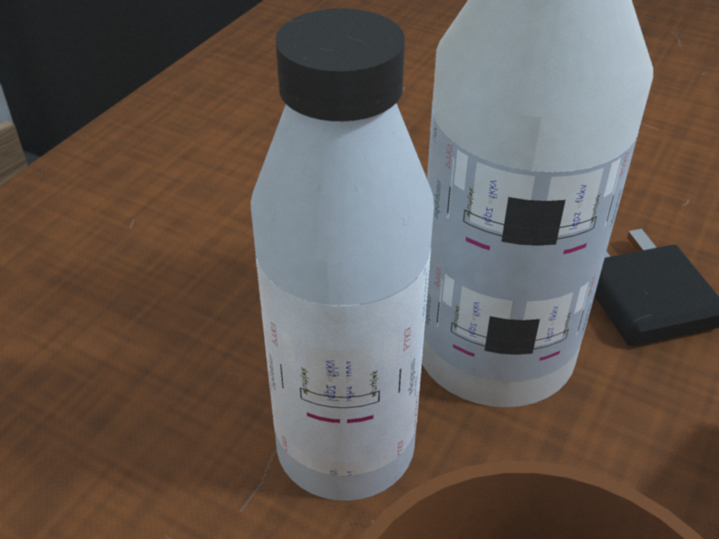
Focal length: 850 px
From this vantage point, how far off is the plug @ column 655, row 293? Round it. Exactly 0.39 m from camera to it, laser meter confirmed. 0.39 m
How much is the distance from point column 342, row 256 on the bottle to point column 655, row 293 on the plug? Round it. 0.2 m
